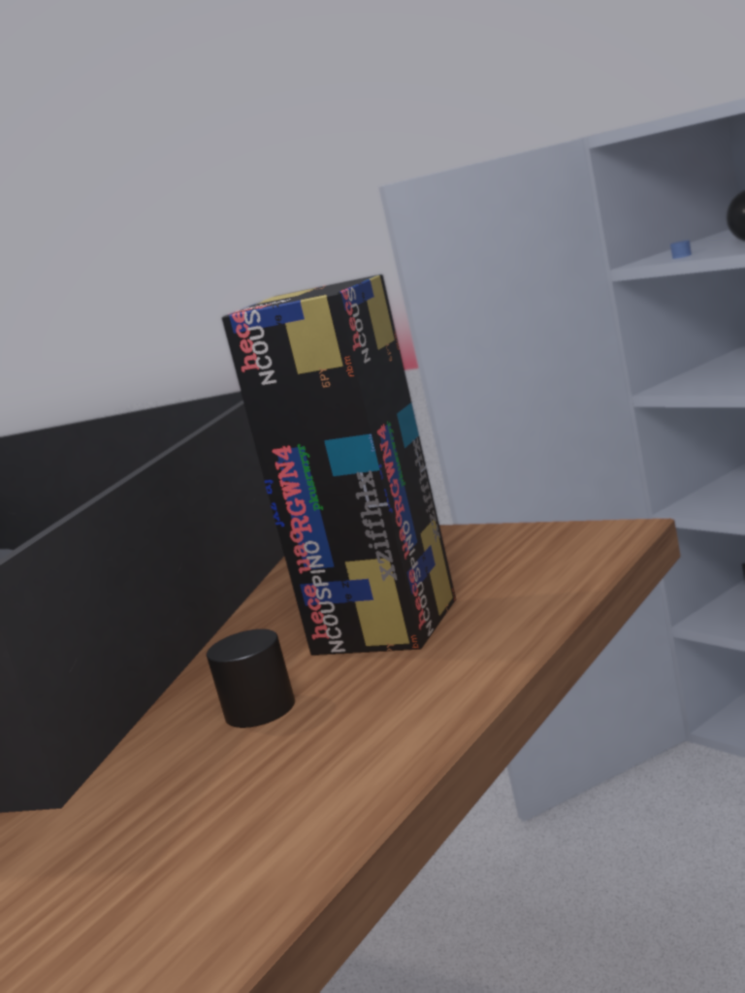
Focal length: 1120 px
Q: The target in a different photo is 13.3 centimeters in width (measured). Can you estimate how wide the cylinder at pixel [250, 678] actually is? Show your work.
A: Depth ≈ 57.1 cm
Edge pixels: (216, 688), (286, 668)
Apparent size = √((286 − 216)² + (688 − 668)²) = 73 px
Physical size = depth × apparent size / focal length = 57.1 × 73 / 1120 = 3.7 cm
